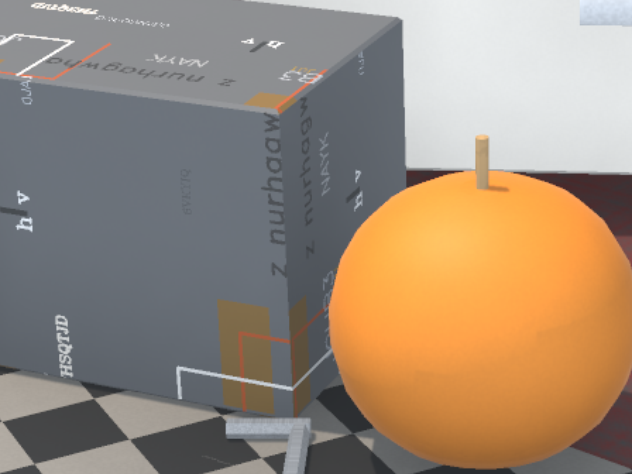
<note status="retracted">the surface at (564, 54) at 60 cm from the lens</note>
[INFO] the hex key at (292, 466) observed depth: 43.8 cm
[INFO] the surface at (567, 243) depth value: 41.6 cm
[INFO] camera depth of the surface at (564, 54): 52 cm
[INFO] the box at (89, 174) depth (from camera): 45.7 cm
